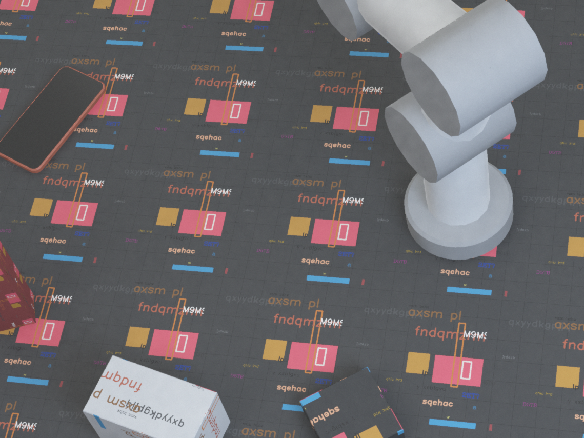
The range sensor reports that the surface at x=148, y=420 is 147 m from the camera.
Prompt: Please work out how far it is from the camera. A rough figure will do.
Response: It looks closer to 147 centimeters, so I'd double-check that 147 m.

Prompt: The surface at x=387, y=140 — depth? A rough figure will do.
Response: The camera is 170 centimeters from the surface at x=387, y=140.

